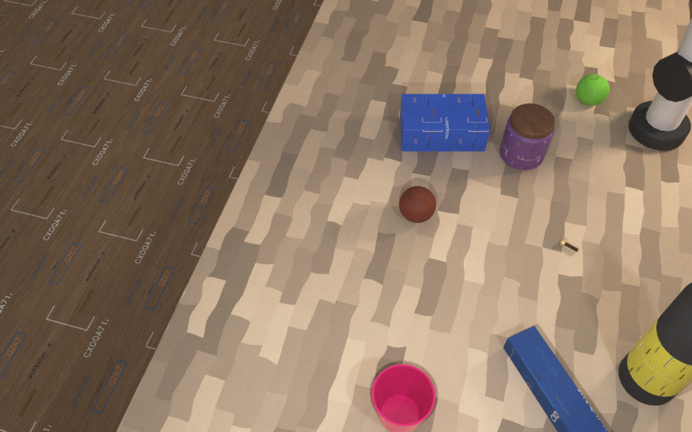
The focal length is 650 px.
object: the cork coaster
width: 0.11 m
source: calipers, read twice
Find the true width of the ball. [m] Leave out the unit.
0.065
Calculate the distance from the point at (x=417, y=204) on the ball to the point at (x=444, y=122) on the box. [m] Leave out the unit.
0.201
